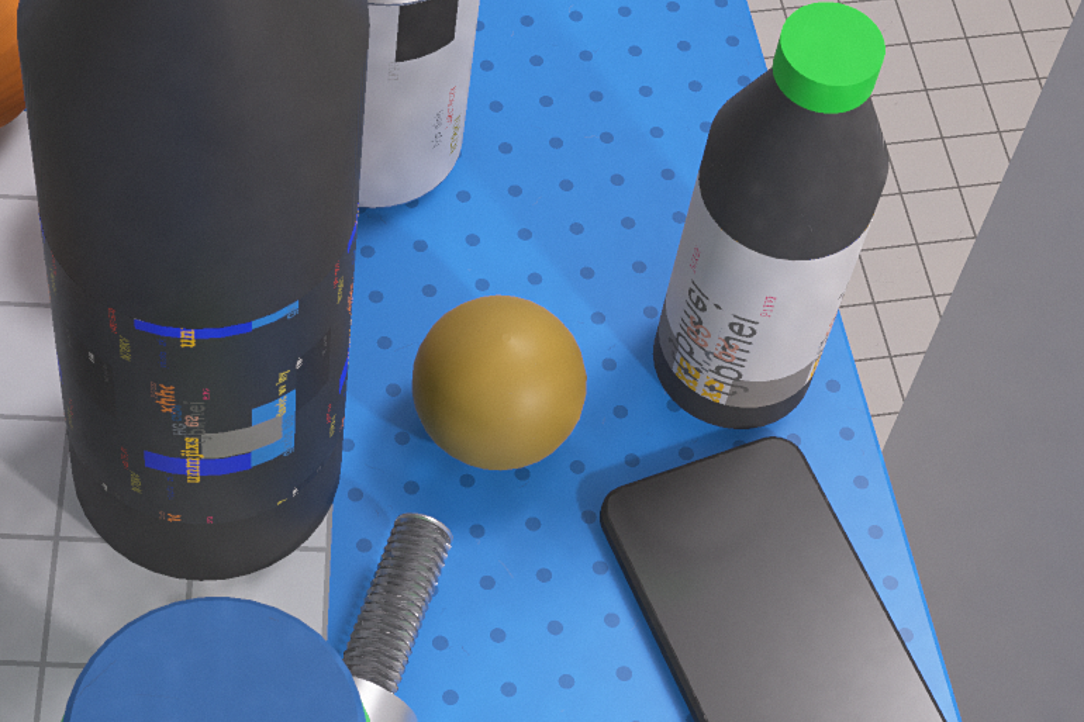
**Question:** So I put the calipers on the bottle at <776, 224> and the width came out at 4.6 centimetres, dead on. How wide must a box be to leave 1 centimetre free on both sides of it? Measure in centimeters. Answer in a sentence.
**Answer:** Going by the figure you gave, it's 6.6 centimetres.

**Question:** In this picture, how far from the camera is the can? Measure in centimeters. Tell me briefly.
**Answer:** Depth: 66.9 centimetres.

